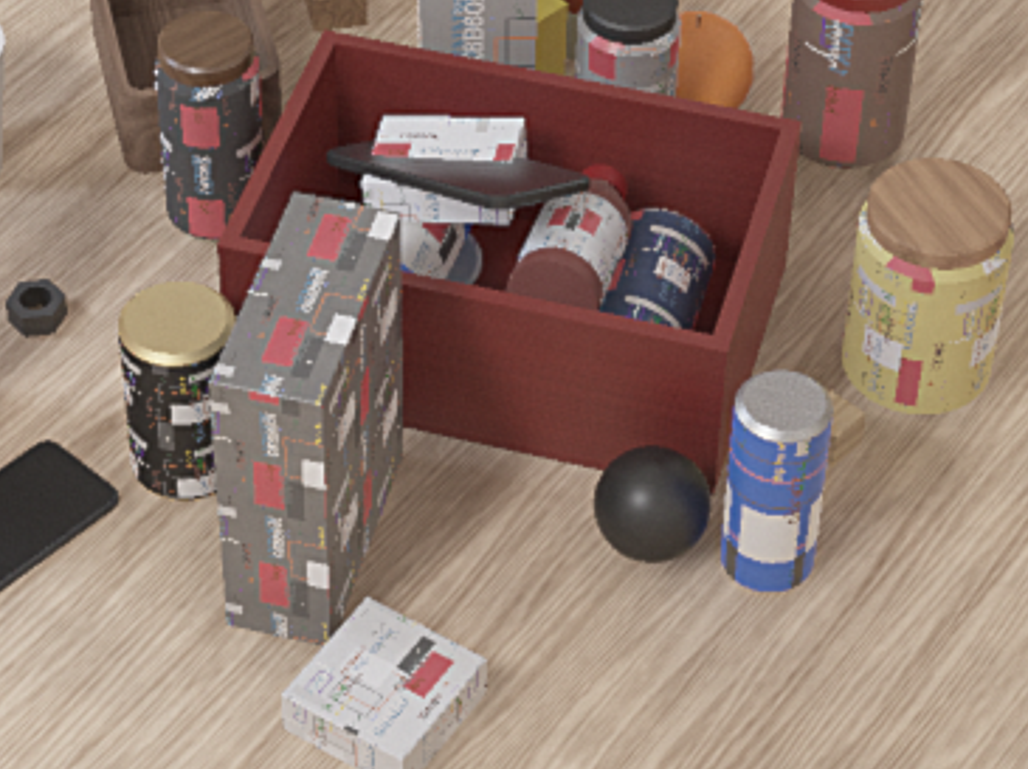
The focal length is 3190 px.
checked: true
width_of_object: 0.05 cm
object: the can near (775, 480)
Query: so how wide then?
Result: I think there's been a mix-up: it looks like 0.05 m, not 0.05 cm.
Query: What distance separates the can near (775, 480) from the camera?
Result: The depth is 1.73 m.
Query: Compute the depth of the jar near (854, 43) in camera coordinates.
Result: Roughly 1.97 m.
